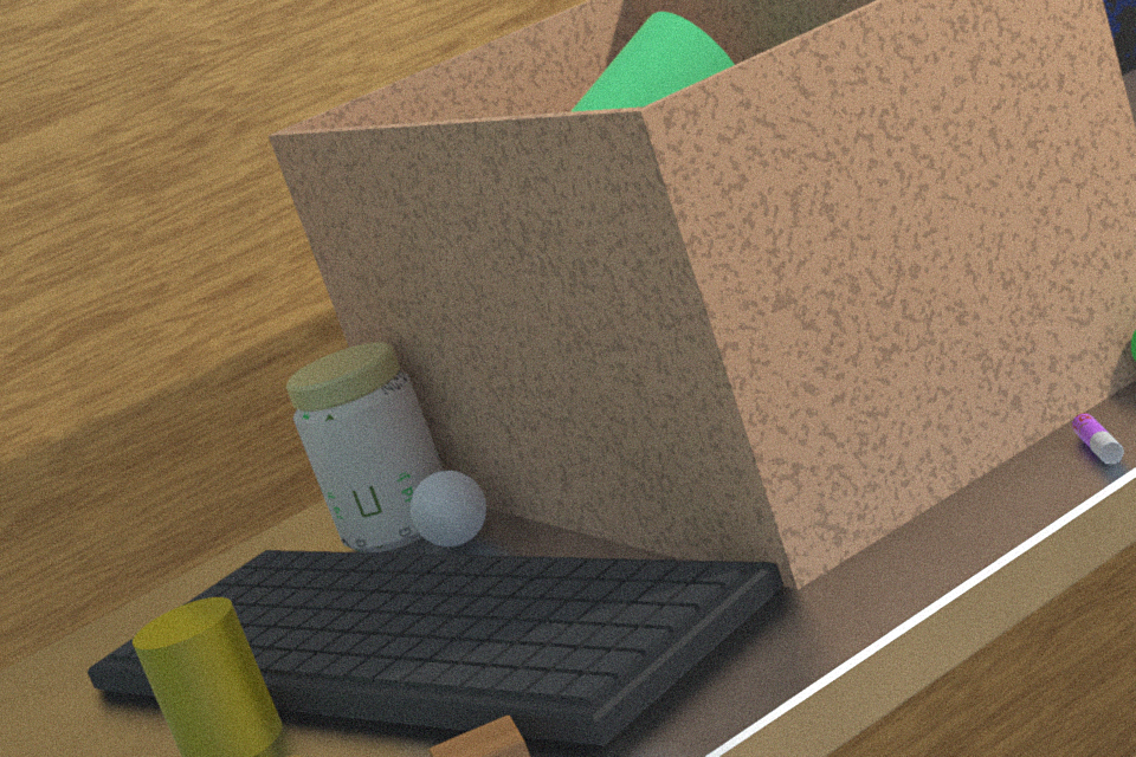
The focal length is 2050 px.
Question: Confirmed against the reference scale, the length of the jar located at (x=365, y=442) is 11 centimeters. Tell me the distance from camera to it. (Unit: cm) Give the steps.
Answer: Physical span ≈ 11.0 cm (from the question)
Edge pixels: (334, 352), (406, 544)
Span in pixels = √((406 - 334)² + (544 - 352)²) = 205 px
Distance = focal length · physical span / span in pixels = 2050 · 11.0 / 205 = 110.0 cm
